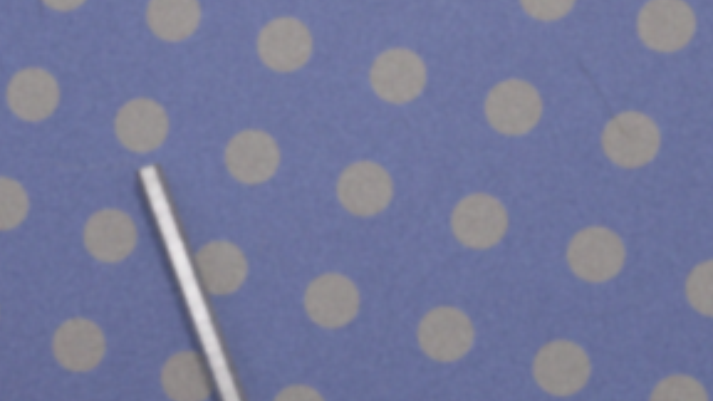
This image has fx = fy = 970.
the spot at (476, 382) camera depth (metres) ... 0.15
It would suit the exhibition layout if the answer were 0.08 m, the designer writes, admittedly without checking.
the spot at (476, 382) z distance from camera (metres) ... 0.15
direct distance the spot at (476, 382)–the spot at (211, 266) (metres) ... 0.04
